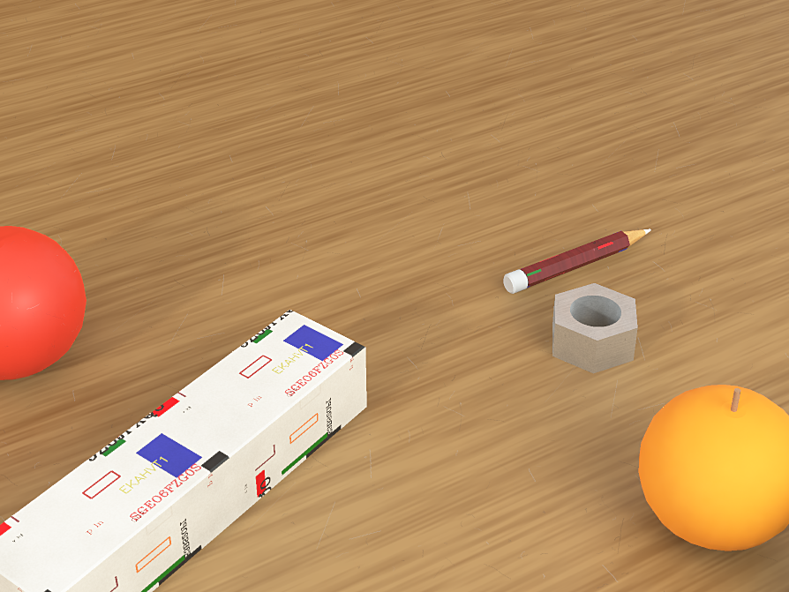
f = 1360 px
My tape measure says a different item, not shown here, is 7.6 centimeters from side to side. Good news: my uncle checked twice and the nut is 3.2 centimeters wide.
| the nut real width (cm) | 3.2 |
